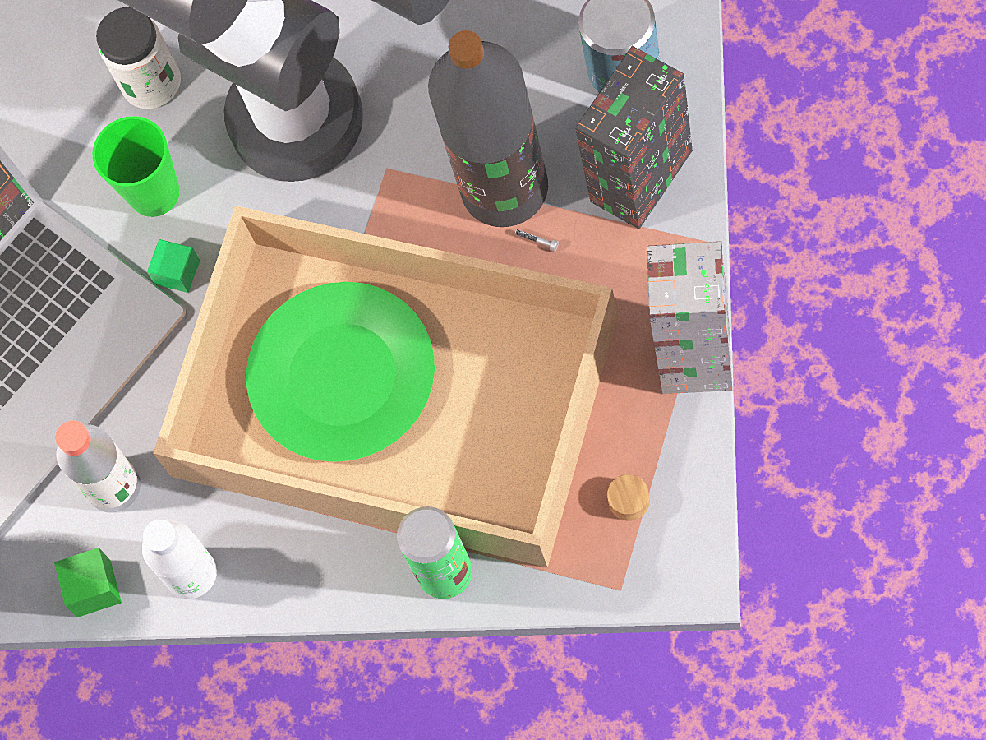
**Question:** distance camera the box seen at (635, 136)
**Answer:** 2.46 m

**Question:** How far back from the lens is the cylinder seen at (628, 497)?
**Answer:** 2.51 m

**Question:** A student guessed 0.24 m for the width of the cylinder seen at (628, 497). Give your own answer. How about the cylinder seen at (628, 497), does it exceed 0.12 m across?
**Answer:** No

